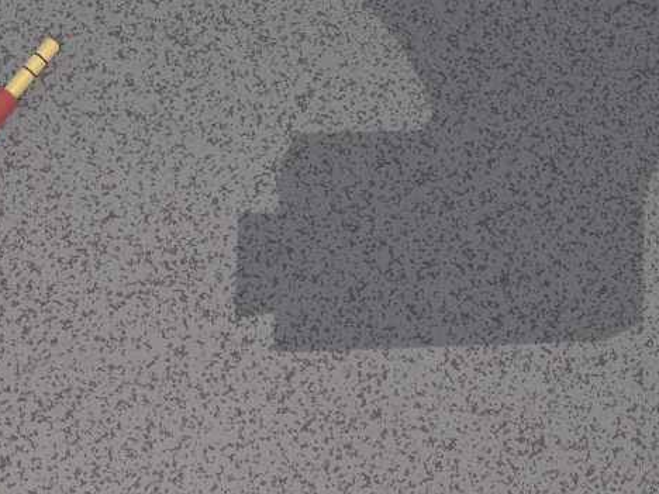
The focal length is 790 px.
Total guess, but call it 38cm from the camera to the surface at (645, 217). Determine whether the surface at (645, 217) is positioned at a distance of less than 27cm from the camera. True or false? false
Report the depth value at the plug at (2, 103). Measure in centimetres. 31cm
